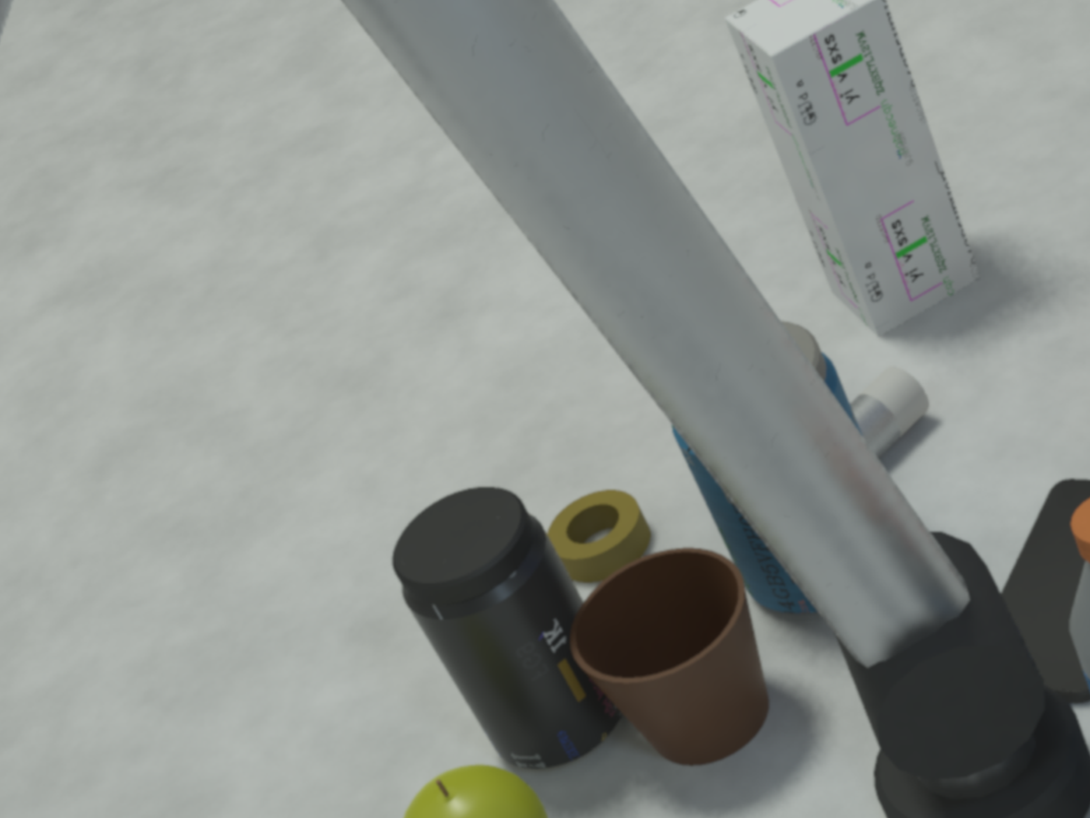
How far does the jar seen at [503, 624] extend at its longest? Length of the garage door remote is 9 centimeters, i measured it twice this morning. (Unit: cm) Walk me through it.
Distance from the camera ≈ 115.9 cm
Endpoints: (439, 499), (578, 756)
Size in the image = √((578 − 439)² + (756 − 499)²) = 292 px
Focal length ≈ 2300 px
Actual size = distance from the camera × size in the image ÷ focal length = 115.9 × 292 ÷ 2300 = 14.7 cm
